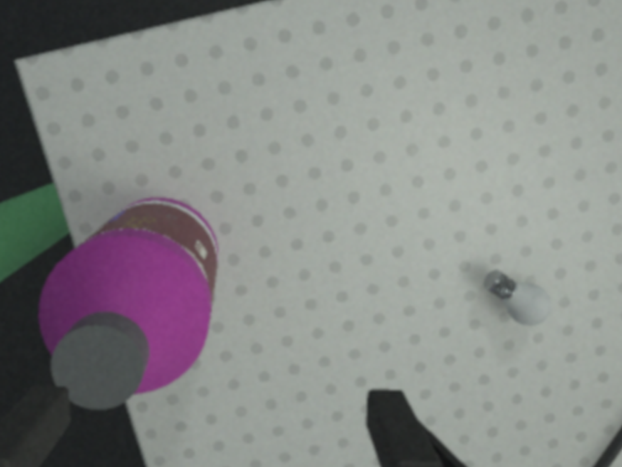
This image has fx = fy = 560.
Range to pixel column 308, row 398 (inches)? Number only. 14.2
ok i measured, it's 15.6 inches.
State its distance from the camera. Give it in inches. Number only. 15.6
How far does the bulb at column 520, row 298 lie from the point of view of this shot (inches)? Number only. 14.7
